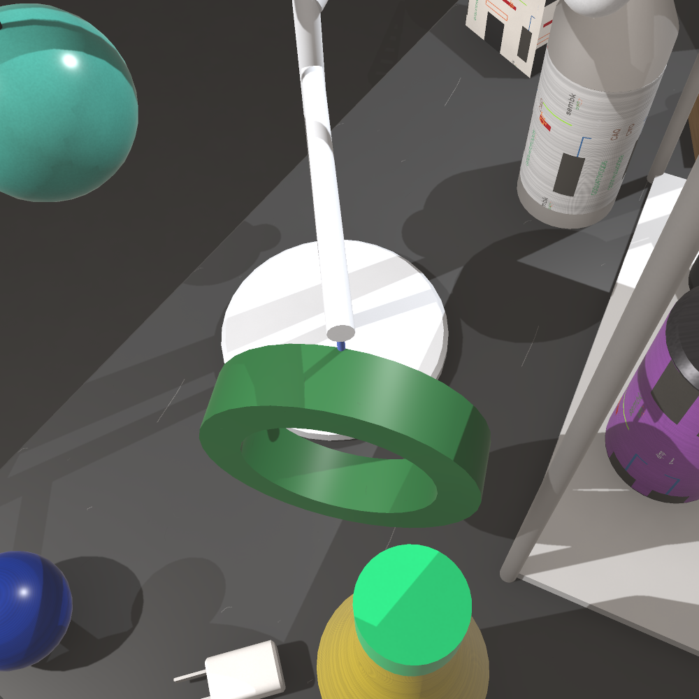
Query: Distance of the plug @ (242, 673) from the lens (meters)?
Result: 0.405 m
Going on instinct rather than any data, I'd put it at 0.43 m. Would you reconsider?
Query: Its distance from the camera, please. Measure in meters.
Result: 0.405 m
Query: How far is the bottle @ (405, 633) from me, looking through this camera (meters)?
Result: 0.208 m
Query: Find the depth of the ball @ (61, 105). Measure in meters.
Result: 0.267 m
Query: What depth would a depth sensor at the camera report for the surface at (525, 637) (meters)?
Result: 0.428 m
